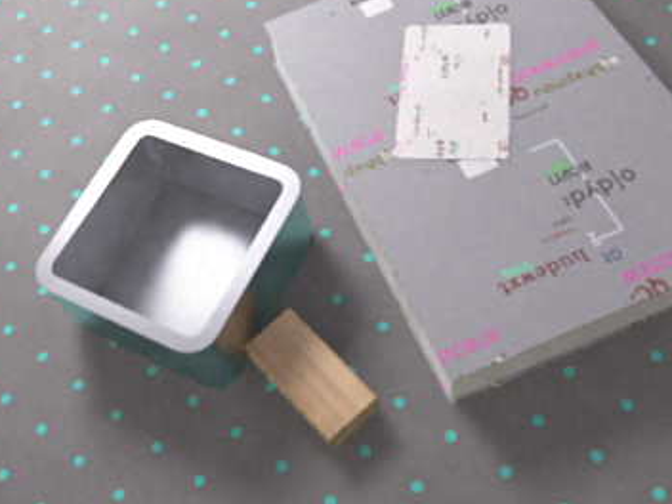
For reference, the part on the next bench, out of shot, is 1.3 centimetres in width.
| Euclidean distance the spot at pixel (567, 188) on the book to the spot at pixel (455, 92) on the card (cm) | 7.7 |
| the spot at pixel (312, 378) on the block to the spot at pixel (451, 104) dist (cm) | 15.6 |
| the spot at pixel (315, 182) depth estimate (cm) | 43.8 |
